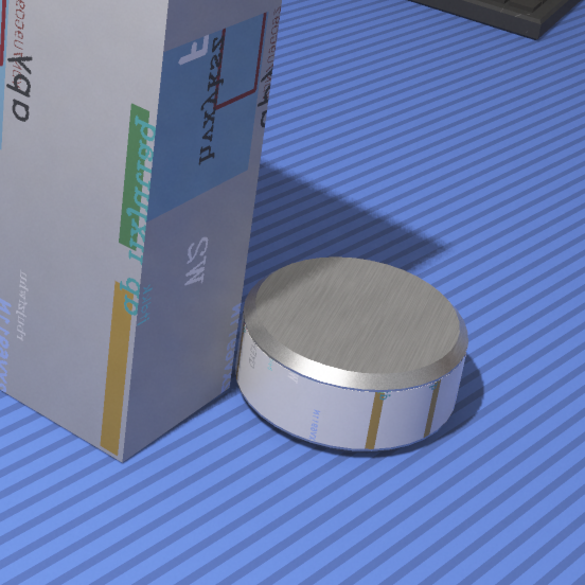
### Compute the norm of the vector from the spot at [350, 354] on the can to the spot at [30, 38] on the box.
roughly 159mm

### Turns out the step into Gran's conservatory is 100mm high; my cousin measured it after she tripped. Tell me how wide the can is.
roughly 82mm

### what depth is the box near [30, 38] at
roughly 477mm

